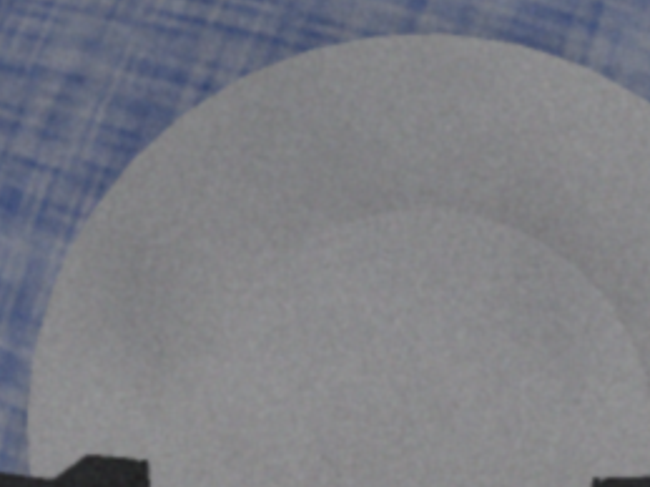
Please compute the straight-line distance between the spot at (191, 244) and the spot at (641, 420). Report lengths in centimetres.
12.5 centimetres.

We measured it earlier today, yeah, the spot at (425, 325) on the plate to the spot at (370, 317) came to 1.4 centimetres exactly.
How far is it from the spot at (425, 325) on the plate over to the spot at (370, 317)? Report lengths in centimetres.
1.4 centimetres.

